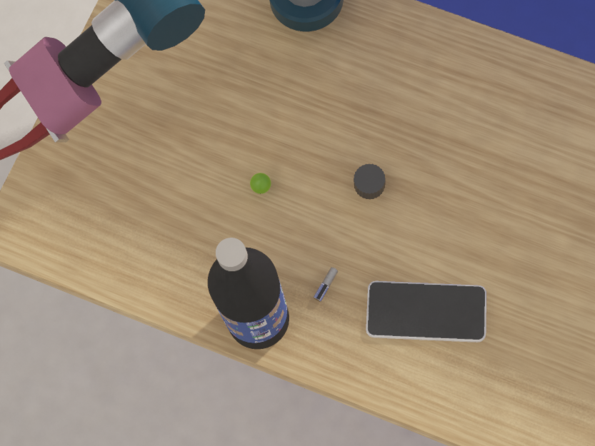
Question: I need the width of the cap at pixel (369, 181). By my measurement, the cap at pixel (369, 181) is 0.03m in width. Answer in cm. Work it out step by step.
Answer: Physical size = 3.0 cm (given)
So the width is 3.0 cm.
